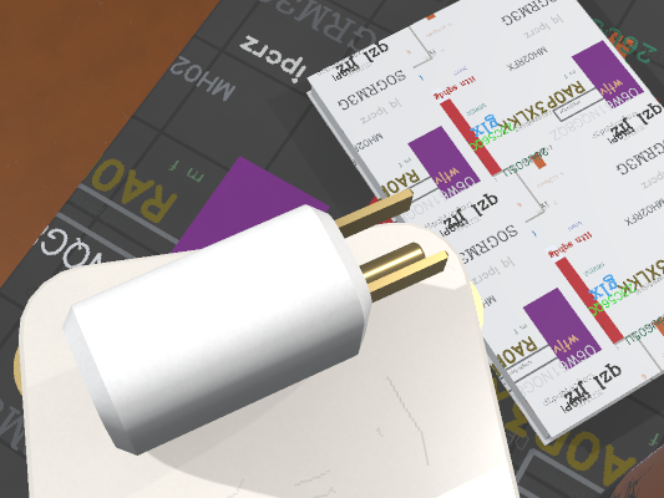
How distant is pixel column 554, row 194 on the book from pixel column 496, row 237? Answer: 3.5 cm
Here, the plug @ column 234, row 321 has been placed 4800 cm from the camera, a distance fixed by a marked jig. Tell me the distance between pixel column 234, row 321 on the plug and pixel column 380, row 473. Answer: 4.3 cm
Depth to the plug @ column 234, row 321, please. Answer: 4800 cm can't be right. It looks like about 18.7 cm.
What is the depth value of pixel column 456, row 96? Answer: 56.4 cm
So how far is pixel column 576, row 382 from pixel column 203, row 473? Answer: 33 cm
